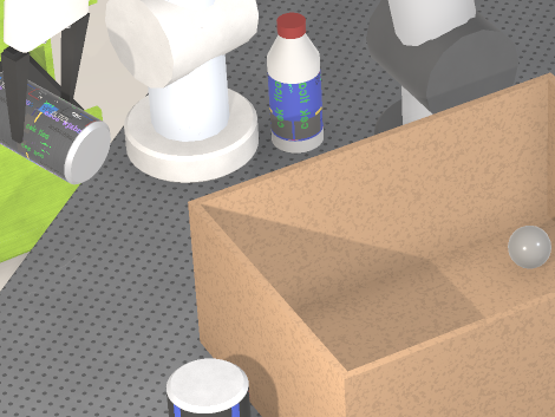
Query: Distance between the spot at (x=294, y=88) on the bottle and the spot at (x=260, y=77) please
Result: approx. 0.17 m
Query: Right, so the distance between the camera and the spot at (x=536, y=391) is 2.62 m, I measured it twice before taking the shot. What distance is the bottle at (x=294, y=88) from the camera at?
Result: approx. 3 m
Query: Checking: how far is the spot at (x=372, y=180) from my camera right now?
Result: approx. 2.8 m
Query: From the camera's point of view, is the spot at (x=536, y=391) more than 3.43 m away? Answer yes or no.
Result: no
